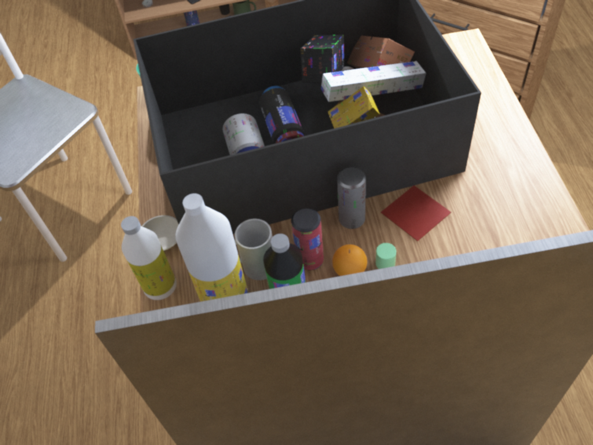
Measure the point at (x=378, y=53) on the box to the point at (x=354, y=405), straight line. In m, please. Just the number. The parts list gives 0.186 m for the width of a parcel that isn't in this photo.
0.748
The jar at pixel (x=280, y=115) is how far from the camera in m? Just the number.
1.336
